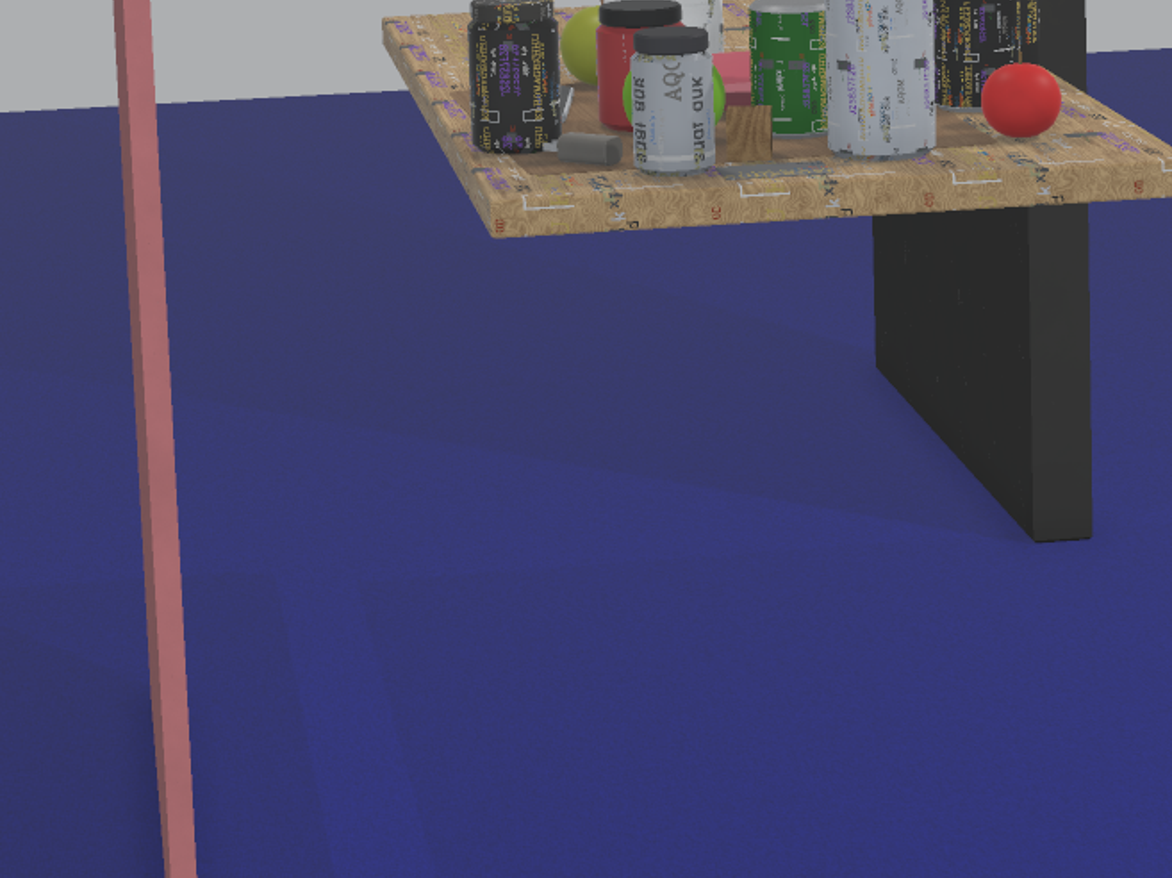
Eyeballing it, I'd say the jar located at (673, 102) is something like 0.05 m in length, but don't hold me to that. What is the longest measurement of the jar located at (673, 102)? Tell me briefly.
About 0.12 m.
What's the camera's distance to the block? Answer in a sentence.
The block sits about 3.13 m away.
